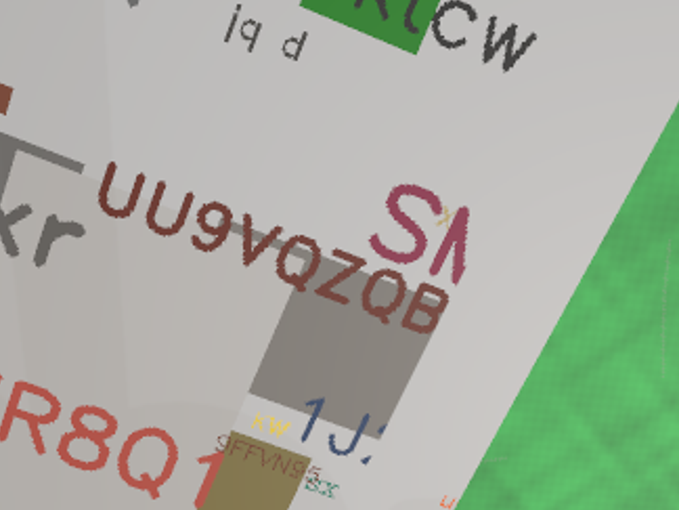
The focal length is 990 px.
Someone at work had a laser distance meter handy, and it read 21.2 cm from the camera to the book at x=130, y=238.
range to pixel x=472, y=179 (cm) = 21.3
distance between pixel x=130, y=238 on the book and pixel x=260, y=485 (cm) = 6.8
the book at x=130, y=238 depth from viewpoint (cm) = 21.2
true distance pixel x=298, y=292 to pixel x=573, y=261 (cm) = 6
